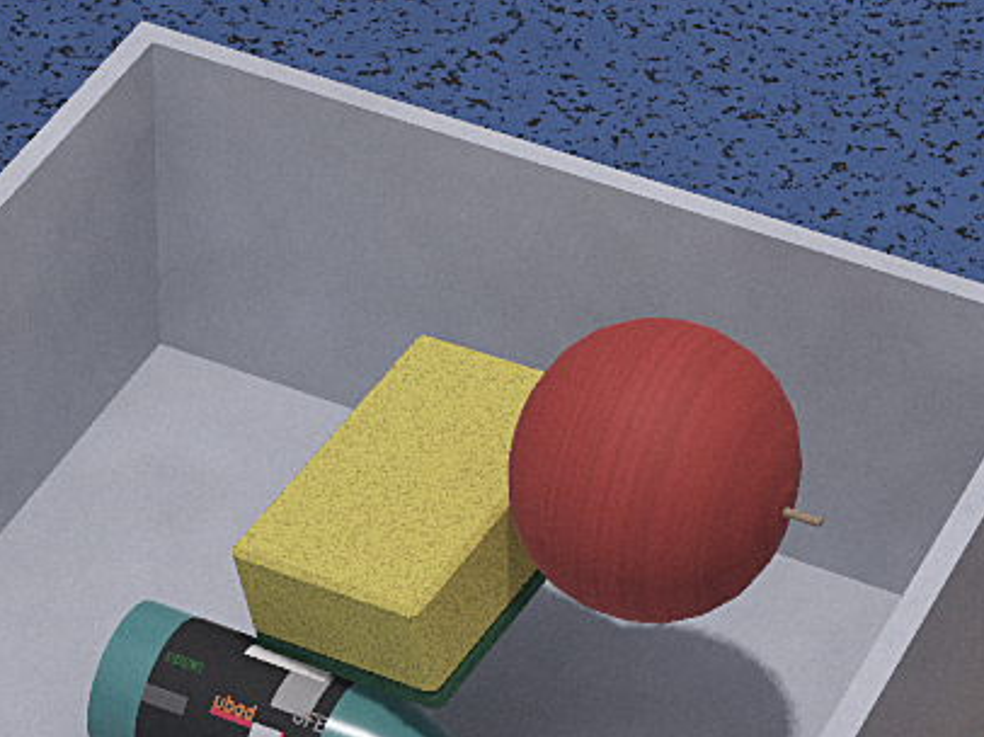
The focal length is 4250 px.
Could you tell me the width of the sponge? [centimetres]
9.2 cm or so.
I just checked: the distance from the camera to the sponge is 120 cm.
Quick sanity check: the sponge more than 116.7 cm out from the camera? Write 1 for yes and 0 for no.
1
